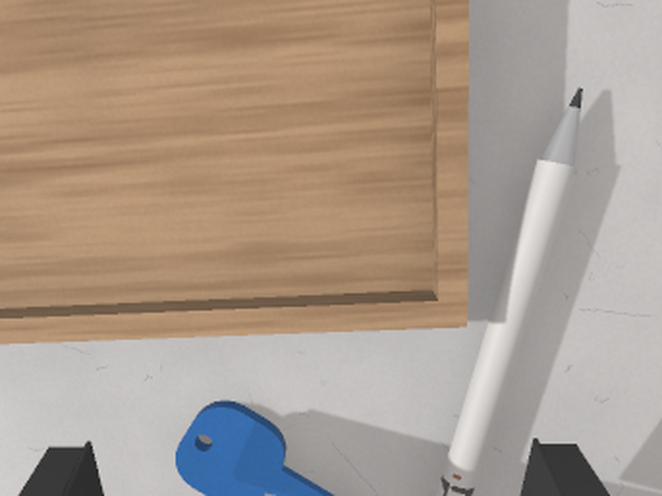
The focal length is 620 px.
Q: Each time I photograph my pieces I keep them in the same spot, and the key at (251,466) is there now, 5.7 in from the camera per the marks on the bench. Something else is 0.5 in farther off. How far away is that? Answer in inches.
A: 6.2 in
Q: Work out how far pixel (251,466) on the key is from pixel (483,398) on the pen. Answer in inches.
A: approx. 2.3 in
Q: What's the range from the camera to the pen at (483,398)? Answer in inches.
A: approx. 5.3 in
